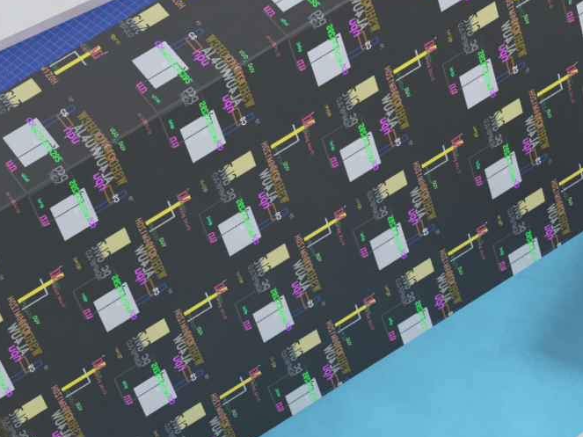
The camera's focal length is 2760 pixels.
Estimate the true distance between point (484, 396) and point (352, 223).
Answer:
97 millimeters
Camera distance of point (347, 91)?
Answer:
1038 millimeters
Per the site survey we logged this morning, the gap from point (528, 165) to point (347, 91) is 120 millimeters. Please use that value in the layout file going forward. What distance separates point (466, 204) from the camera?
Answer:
1175 millimeters
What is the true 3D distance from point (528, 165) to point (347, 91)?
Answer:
120 millimeters
